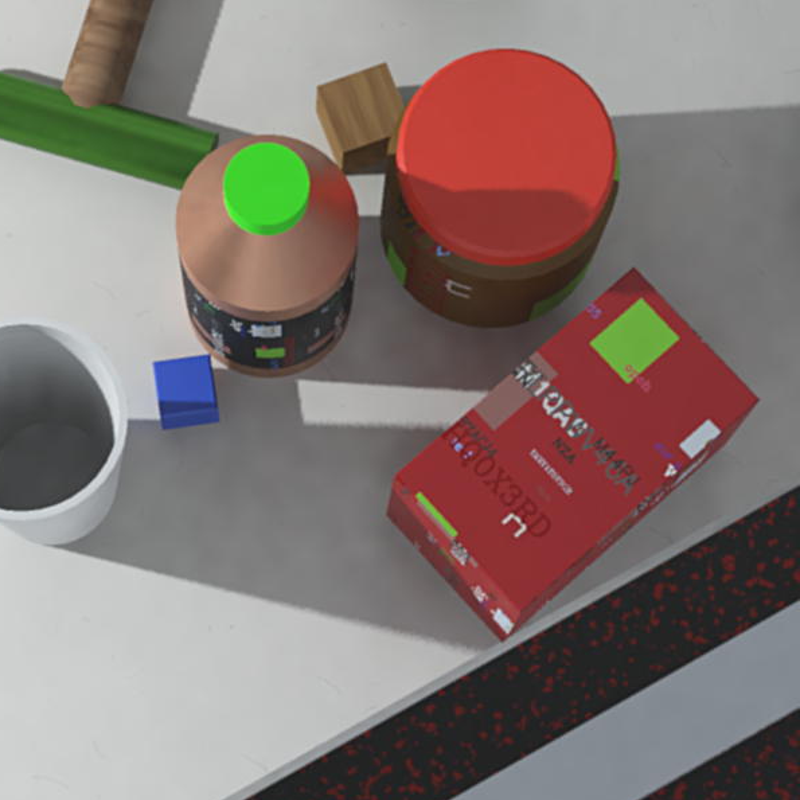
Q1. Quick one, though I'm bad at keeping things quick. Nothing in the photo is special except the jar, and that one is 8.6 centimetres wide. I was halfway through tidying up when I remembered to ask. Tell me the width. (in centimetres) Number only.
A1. 8.6

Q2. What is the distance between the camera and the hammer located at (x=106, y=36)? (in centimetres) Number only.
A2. 103.1

